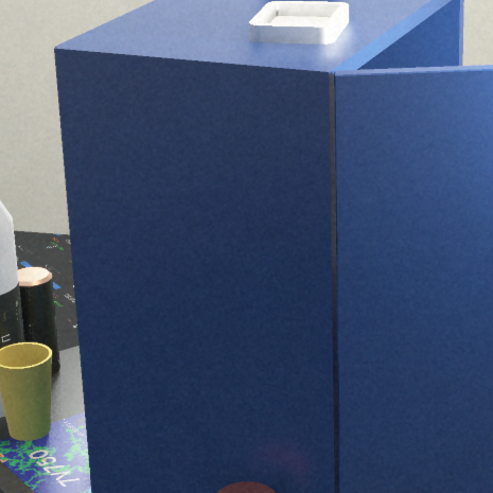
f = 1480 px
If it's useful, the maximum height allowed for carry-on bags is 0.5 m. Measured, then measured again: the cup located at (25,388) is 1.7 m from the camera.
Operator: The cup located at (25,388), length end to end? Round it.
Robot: about 0.1 m
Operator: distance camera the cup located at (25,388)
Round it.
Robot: 1.7 m
